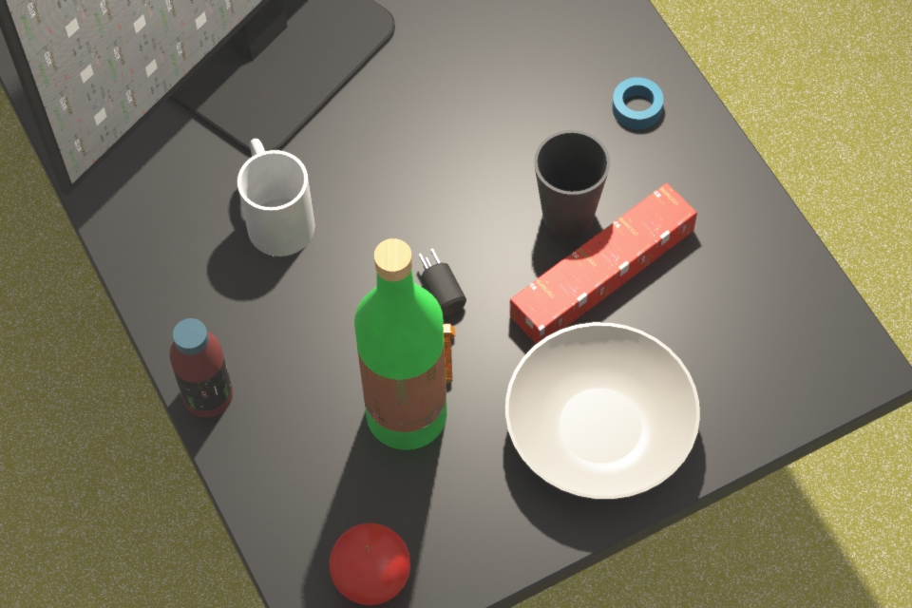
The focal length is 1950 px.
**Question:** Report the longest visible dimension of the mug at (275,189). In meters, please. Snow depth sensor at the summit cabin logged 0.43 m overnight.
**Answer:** 0.1 m.

